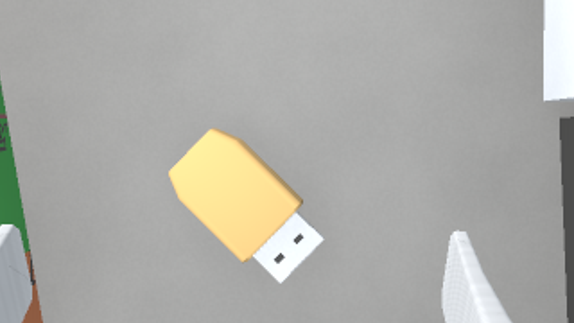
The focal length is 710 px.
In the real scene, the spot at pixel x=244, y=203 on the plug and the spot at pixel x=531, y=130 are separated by 68 millimeters, point to point.
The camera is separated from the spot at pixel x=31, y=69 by 173 millimeters.
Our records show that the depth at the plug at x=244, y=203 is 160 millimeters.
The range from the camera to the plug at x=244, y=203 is 160 millimeters.
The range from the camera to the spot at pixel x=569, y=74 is 140 millimeters.
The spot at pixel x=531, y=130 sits 162 millimeters from the camera.
